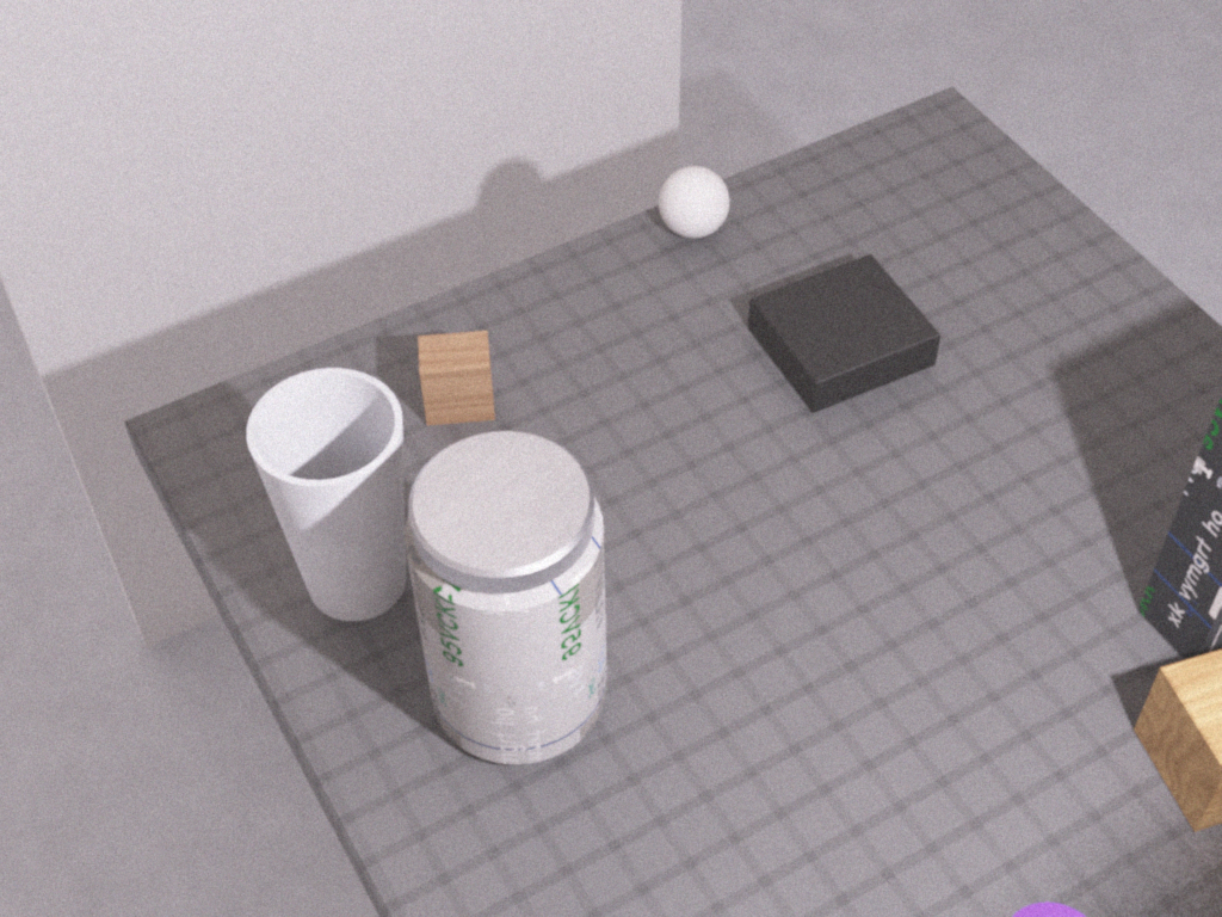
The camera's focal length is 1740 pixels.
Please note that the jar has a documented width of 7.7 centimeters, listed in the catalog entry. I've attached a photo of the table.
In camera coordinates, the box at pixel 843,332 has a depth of 90.8 centimeters.
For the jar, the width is 7.7 centimeters.
